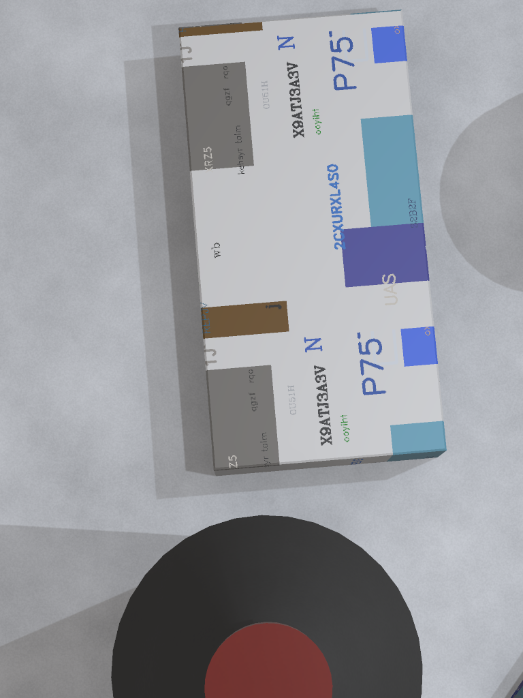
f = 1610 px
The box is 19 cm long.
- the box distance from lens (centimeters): 67.1
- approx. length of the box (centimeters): 19
